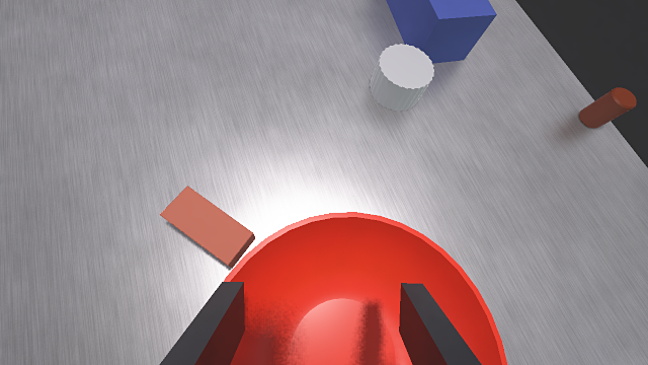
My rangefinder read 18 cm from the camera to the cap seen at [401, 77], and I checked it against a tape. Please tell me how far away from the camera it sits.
Along the camera's viewing axis, the cap seen at [401, 77] is 18 cm out.
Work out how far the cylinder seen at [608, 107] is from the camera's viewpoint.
Along the camera's viewing axis, the cylinder seen at [608, 107] is 19.6 cm out.
